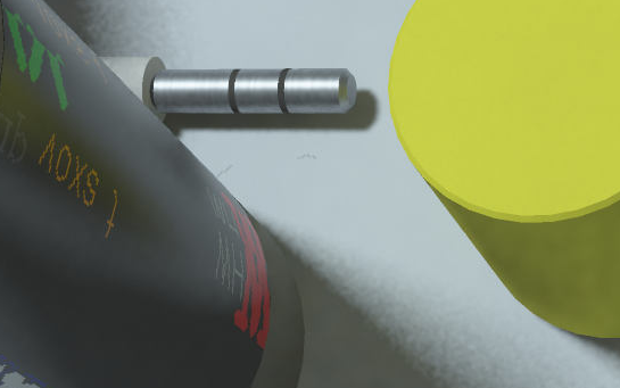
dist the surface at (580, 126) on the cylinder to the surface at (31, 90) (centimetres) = 6.7
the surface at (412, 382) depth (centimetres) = 31.7
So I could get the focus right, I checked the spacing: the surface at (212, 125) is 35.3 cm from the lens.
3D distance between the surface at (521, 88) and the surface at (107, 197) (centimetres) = 5.3
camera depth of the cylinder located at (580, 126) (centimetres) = 28.1
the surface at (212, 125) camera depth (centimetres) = 35.3
